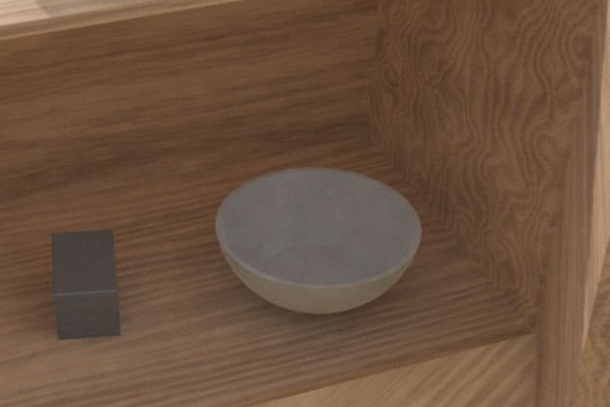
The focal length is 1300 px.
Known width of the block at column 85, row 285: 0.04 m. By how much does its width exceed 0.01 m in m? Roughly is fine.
0.03
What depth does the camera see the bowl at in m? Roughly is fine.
0.92
